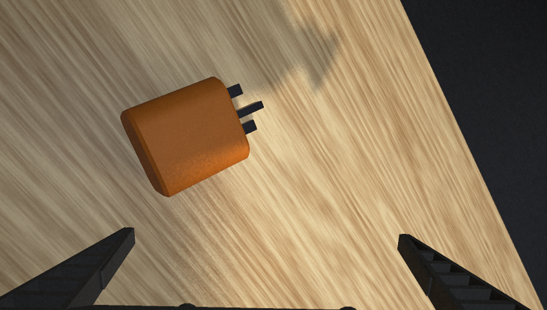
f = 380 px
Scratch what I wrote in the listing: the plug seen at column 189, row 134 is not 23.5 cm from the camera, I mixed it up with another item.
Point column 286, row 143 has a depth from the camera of 24.4 cm.
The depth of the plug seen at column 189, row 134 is 17.5 cm.
